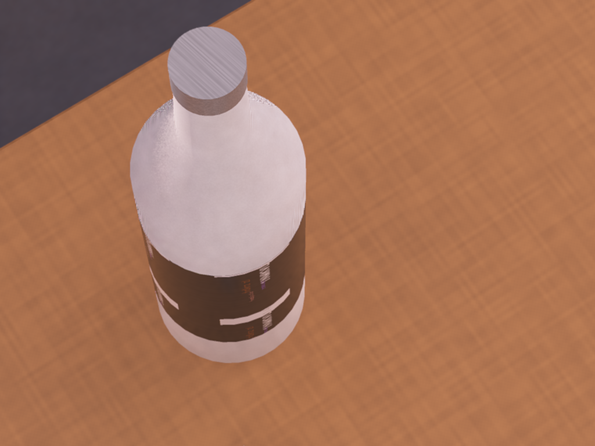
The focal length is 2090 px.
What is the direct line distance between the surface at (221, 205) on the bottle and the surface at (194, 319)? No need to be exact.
It's about 6 in.

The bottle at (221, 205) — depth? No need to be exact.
The depth is 34 in.

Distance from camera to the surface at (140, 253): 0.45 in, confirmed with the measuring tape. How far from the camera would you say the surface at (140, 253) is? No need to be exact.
That 0.45 in doesn't fit this picture. I'd estimate 43 in.

